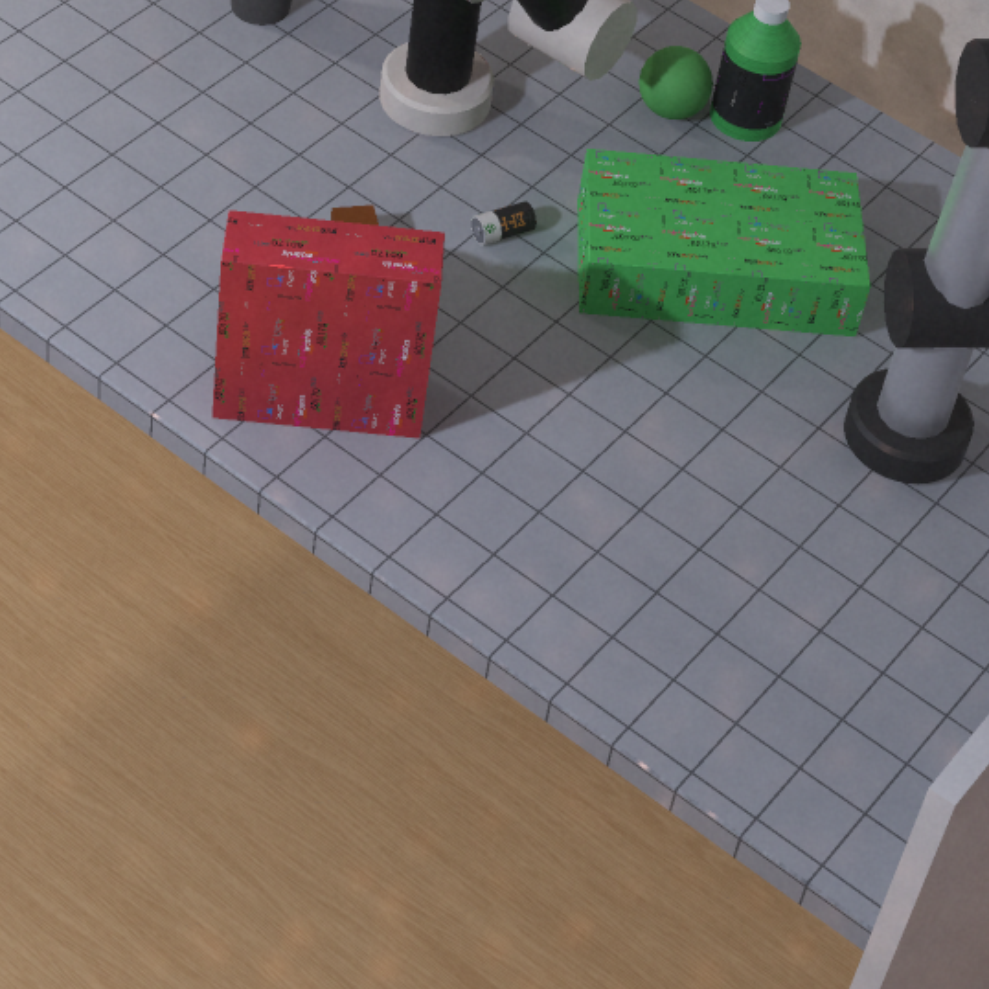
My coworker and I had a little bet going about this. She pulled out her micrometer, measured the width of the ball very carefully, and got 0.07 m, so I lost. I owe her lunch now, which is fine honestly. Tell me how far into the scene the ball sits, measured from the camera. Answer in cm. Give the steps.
Physical size ≈ 7.0 cm, as given
Endpoints: (640, 82), (712, 82)
Size in the image = 712 - 640 = 72 px
Focal length ≈ 2680 px
Depth = focal length * physical size / size in the image = 2680 * 7.0 / 72 = 260.6 cm
